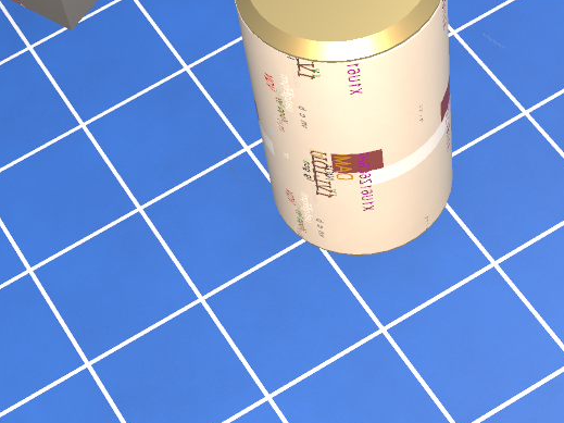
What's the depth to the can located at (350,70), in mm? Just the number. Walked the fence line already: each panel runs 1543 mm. 503
